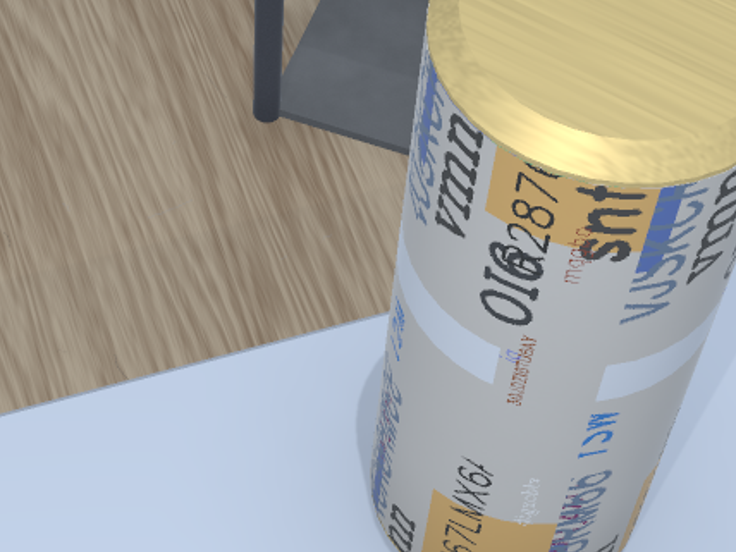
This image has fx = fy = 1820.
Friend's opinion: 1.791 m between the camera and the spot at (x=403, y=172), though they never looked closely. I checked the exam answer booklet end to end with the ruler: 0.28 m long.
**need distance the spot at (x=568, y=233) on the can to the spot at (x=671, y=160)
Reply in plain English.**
The 3D distance between the spot at (x=568, y=233) on the can and the spot at (x=671, y=160) comes to 0.018 m.

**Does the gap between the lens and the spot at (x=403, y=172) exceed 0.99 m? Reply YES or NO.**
YES

